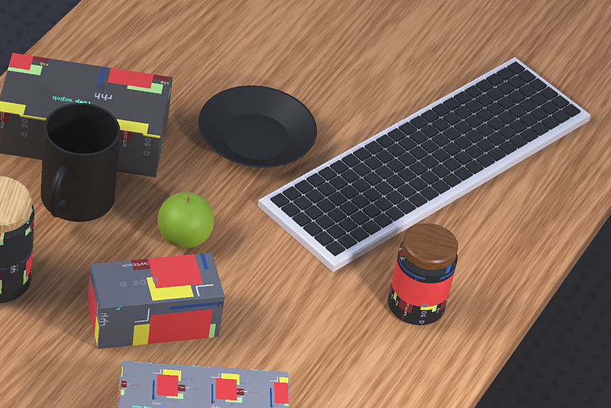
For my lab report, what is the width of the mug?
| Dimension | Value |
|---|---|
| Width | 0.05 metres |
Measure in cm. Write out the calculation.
Physical size = 5.0 cm, as given
There's nothing to calculate: the width is 5.0 cm.
